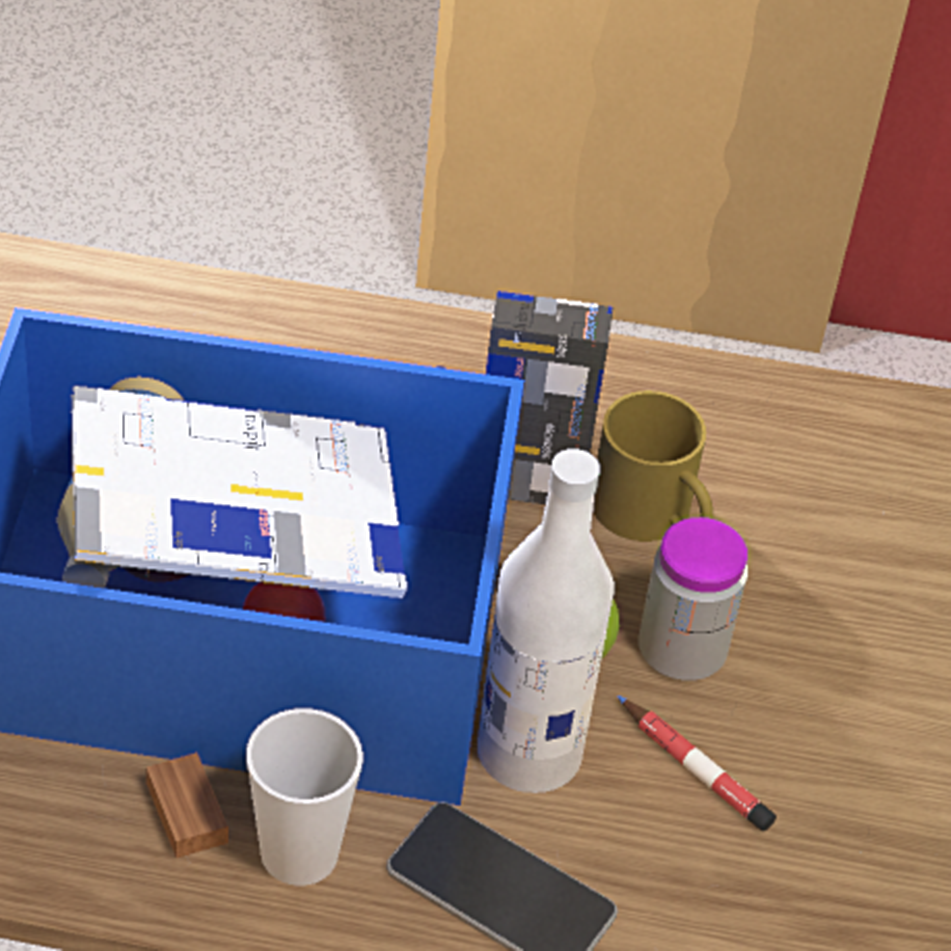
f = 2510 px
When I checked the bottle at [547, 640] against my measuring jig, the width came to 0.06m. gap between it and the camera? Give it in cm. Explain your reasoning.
Physical size ≈ 6.0 cm (given)
Edges: (496, 611), (604, 630)
Size in pixels = sqrt((604 - 496)^2 + (630 - 611)^2) = 110 px
Distance = focal length * physical size / size in pixels = 2510 * 6.0 / 110 = 136.9 cm
